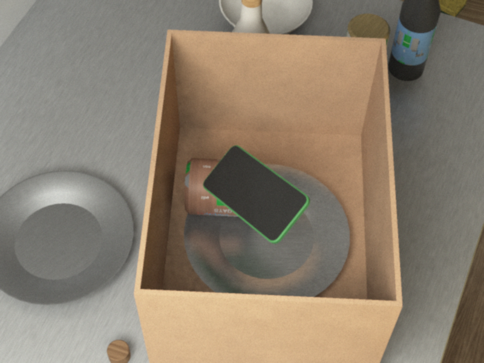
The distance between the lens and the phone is 43.9 in.
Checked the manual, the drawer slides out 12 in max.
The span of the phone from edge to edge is 3 in.
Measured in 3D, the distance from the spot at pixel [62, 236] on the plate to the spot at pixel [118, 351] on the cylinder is 8.3 in.
